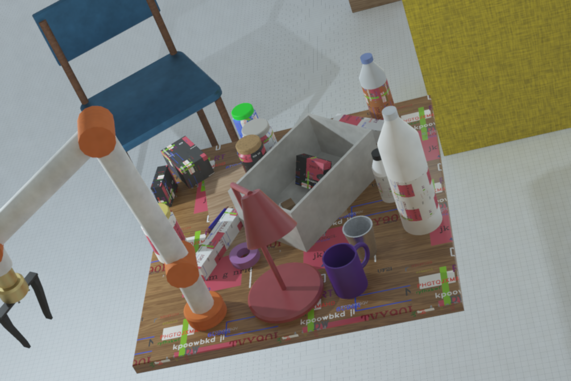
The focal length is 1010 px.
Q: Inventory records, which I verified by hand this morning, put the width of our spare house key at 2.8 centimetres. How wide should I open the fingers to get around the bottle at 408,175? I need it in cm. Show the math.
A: Depth ≈ 210.8 cm
Edges: (387, 176), (427, 163)
Apparent span = sqrt((427 - 387)^2 + (176 - 163)^2) = 42 px
True span = depth * apparent span / focal length = 210.8 * 42 / 1010 = 8.8 cm
